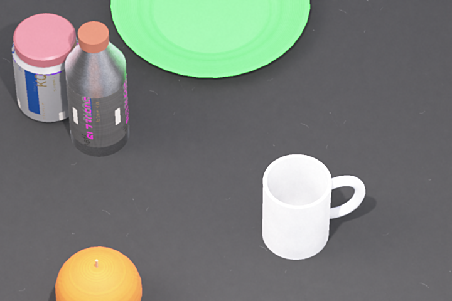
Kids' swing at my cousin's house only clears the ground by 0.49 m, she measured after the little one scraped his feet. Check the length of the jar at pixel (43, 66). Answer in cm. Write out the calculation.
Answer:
Depth ~ 241.6 cm
Endpoints: (35, 119), (49, 14)
Size in the image = sqrt((49 - 35)**2 + (119 - 14)**2) = 106 px
Focal length ~ 2370 px
Real size = depth * size in the image / focal length = 241.6 * 106 / 2370 = 10.8 cm
